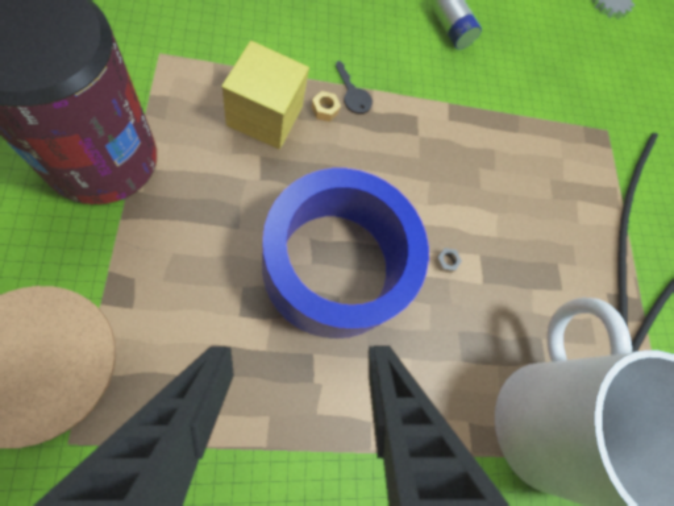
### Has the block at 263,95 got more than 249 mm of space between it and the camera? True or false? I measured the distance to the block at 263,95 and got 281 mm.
true

